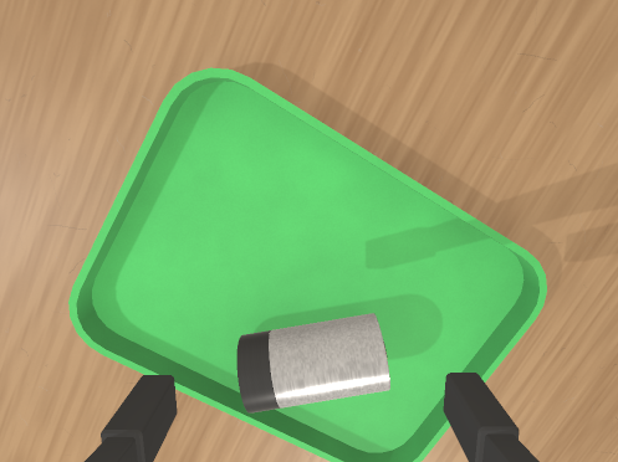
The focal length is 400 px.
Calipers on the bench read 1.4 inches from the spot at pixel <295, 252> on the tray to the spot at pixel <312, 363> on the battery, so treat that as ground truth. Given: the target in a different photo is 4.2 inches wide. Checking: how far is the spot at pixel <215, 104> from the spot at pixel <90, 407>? 4.7 inches.
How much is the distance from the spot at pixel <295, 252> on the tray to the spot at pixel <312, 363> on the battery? 1.4 inches.
